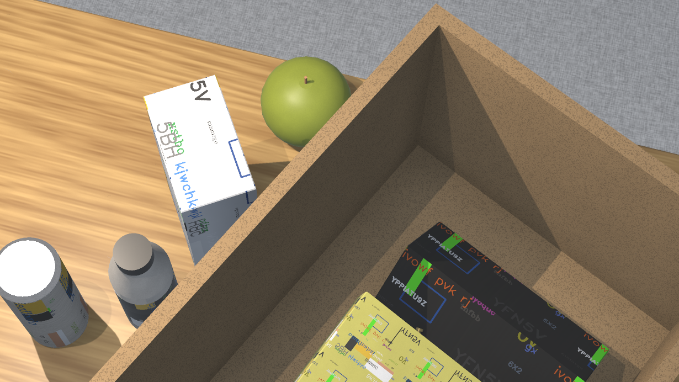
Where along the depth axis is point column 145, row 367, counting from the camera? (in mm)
886 millimetres
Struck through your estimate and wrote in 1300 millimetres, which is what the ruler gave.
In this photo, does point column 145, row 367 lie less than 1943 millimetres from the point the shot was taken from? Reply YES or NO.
YES
